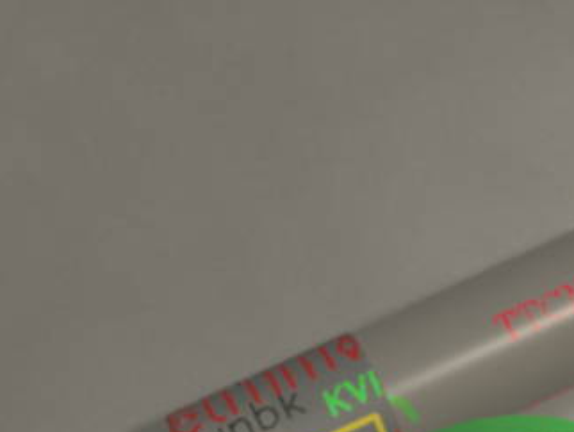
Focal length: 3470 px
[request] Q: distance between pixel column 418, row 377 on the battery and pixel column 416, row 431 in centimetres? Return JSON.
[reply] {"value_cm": 0.8}
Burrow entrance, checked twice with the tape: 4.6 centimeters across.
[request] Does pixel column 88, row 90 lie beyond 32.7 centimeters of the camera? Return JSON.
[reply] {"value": true}
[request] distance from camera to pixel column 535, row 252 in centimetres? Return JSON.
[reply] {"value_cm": 49.4}
